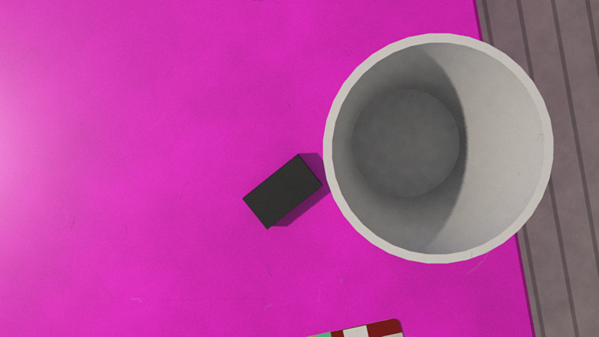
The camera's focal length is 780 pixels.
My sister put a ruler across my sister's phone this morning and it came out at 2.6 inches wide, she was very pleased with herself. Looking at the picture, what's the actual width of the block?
0.7 inches
